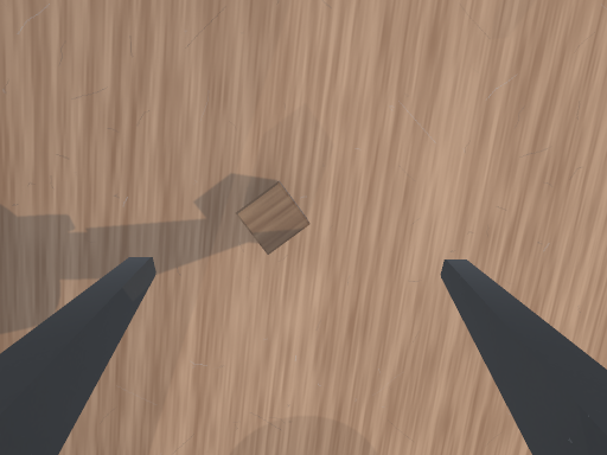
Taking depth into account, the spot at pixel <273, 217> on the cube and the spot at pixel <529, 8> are 158 millimeters apart.
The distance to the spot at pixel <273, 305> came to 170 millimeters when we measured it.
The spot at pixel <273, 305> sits 170 millimeters from the camera.
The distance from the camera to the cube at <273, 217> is 140 millimeters.
